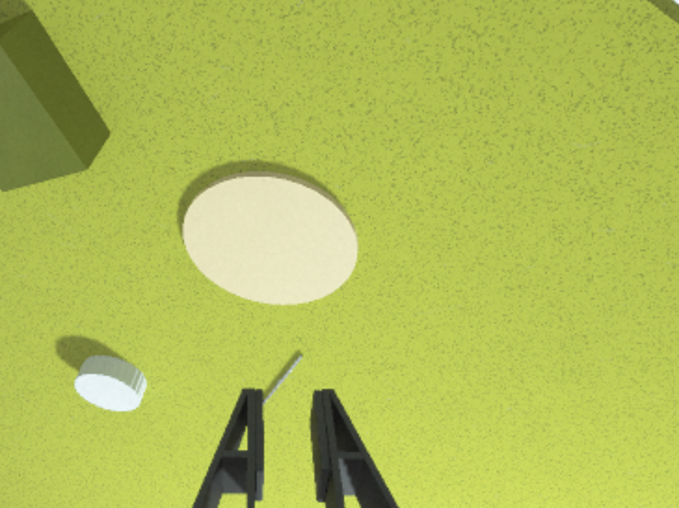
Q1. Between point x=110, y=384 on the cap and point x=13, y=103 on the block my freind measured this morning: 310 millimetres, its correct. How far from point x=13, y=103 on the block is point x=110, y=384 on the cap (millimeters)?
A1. 310 millimetres

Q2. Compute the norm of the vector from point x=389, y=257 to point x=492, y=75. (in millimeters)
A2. 139 millimetres

